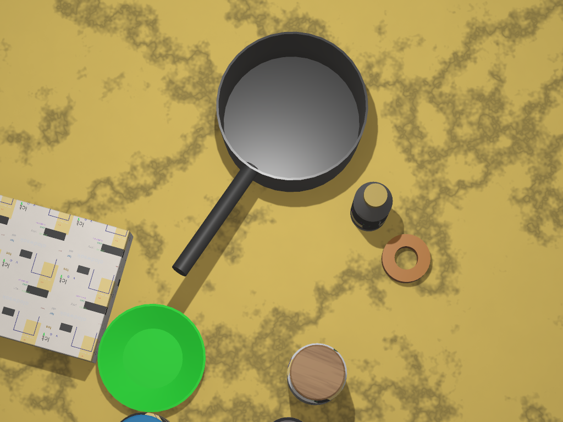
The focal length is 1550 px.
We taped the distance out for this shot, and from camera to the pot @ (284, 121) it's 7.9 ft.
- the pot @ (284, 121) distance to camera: 7.9 ft
